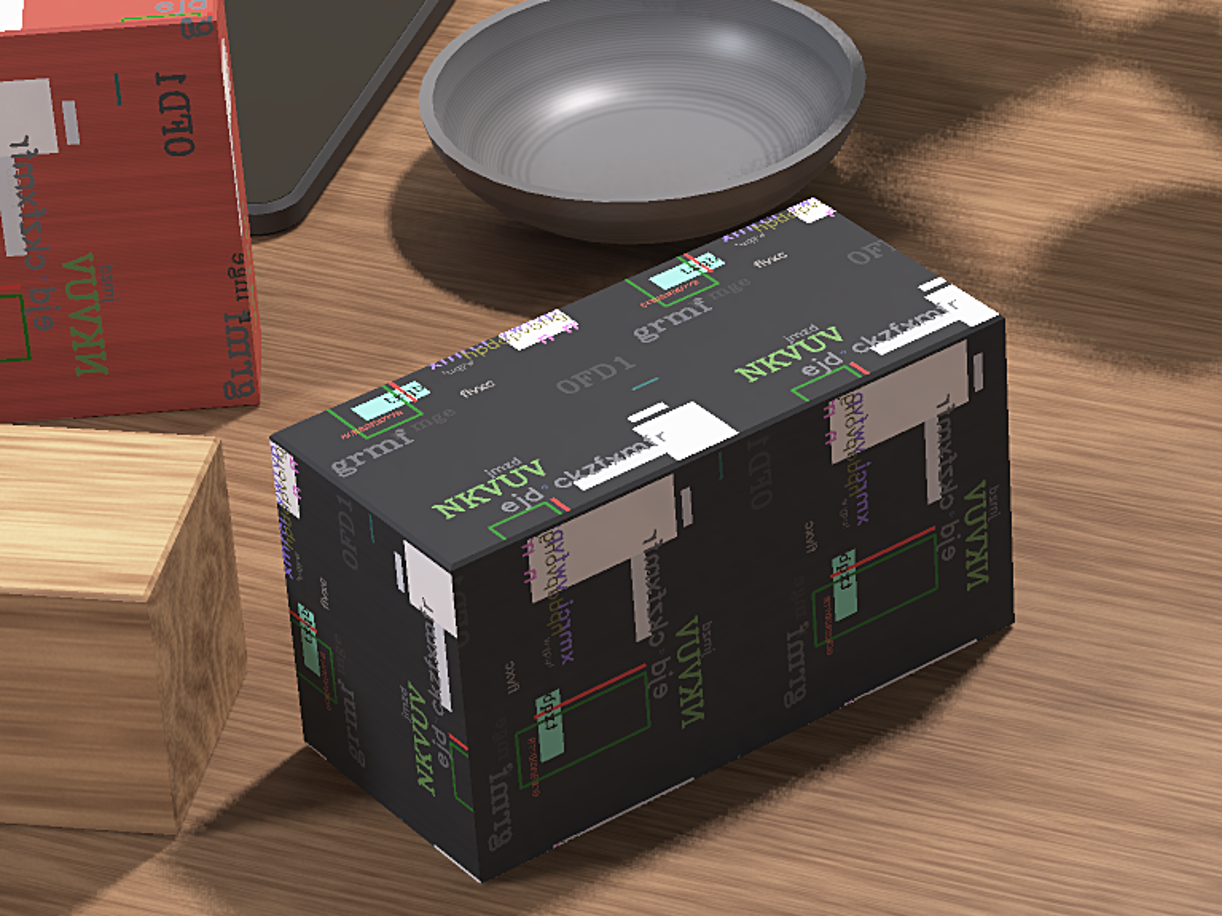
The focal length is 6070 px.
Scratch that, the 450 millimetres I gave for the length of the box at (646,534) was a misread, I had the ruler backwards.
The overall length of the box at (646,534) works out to 148 millimetres.
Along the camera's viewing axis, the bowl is 1360 millimetres out.
